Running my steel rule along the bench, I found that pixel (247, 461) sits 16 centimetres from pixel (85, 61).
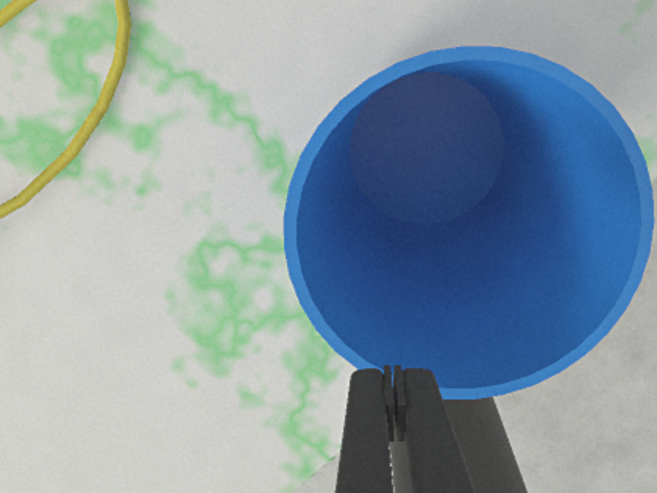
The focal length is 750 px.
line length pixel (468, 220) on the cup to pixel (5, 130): 16 centimetres
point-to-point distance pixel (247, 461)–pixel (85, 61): 16 centimetres
